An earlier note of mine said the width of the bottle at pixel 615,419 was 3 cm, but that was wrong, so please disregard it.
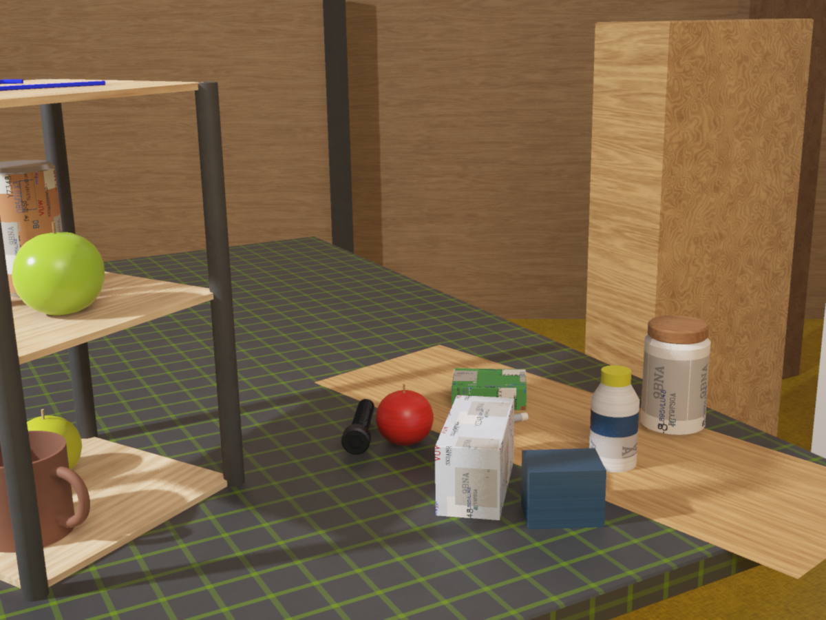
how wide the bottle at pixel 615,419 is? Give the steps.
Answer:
Distance: about 102.6 cm
Opposite edges: (591, 417), (638, 419)
Size in pixels = sqrt((638 - 591)^2 + (419 - 417)^2) = 47 px
Focal length: about 1010 px
True size = distance * size in pixels / focal length = 102.6 * 47 / 1010 = 4.8 cm
